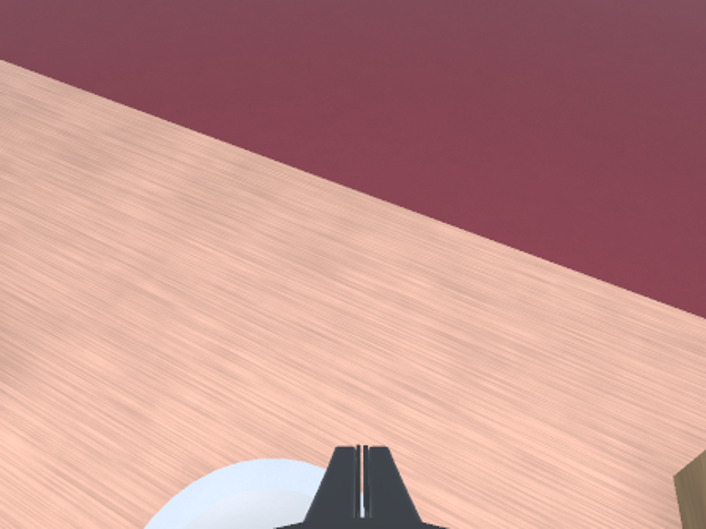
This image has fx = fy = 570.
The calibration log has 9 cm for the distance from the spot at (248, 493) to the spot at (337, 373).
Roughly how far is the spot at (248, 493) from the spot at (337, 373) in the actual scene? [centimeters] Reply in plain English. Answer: I get 9 cm.
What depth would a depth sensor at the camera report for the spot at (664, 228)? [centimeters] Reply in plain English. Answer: 152.5 cm from the camera.
